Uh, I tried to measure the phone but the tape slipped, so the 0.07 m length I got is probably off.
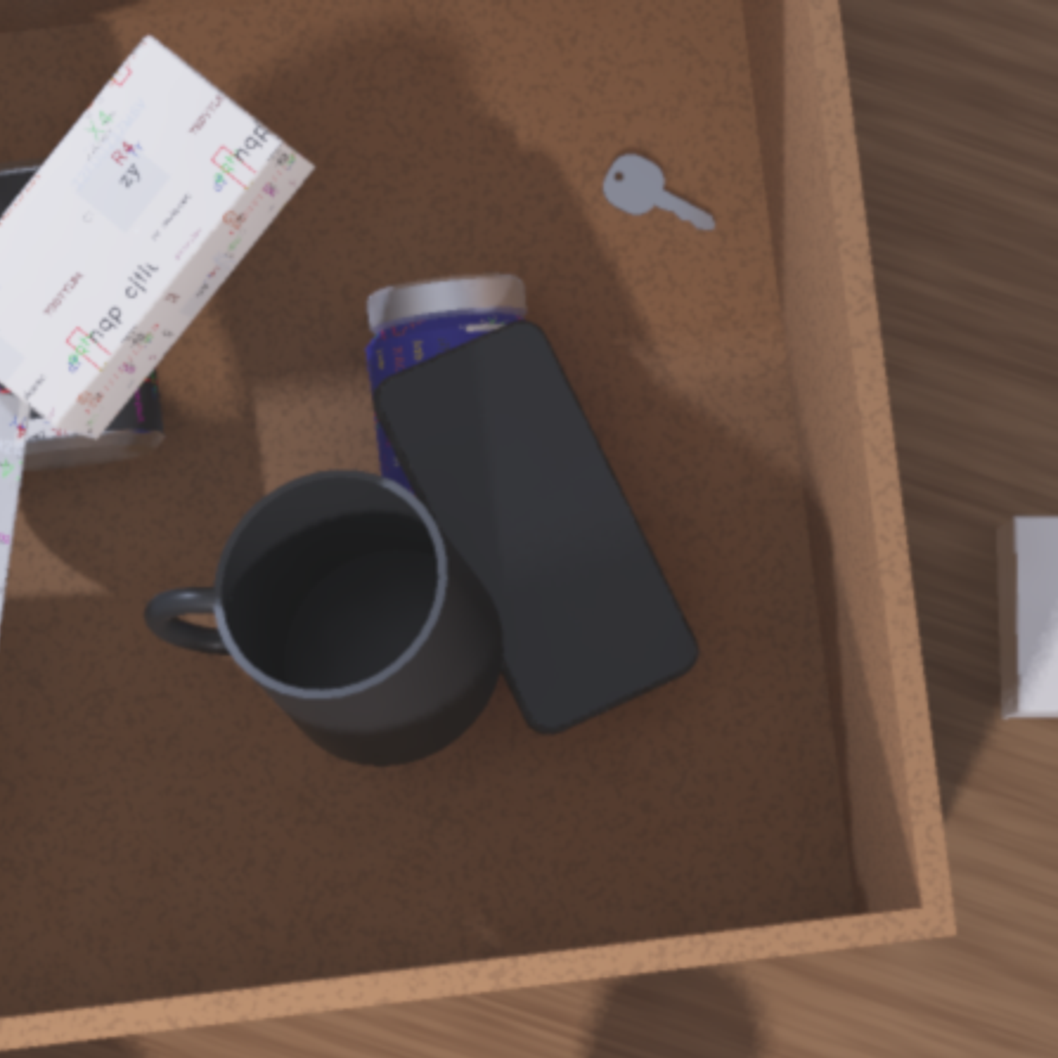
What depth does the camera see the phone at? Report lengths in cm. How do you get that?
Real size ≈ 14.6 cm
Opposite edges: (450, 351), (621, 702)
Apparent size = √((621 - 450)² + (702 - 351)²) = 390 px
Focal length ≈ 4820 px
Depth = focal length × real size / apparent size = 4820 × 14.6 / 390 = 180.4 cm
